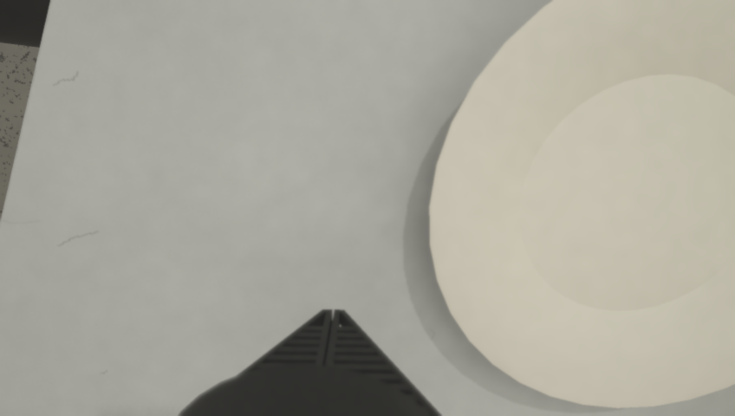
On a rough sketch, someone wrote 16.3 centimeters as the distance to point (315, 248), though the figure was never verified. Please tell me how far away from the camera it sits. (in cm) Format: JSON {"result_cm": 14.5}
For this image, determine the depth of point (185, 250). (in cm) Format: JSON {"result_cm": 14.5}
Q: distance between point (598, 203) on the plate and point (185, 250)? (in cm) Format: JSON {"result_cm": 14.5}
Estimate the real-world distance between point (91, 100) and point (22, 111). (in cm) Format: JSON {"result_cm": 115.5}
